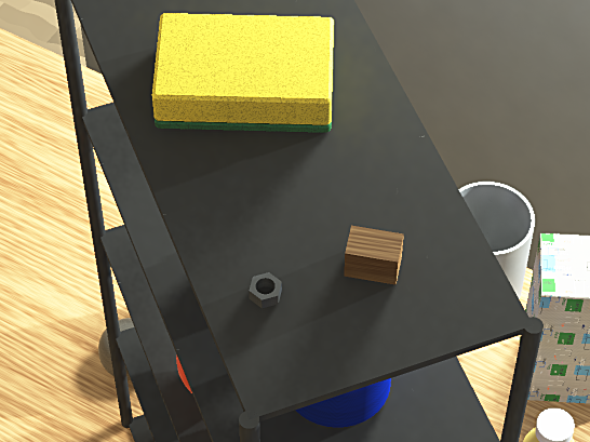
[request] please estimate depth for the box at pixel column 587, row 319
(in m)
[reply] 1.459
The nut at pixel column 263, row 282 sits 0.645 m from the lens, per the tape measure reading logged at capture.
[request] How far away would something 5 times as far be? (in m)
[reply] 3.225
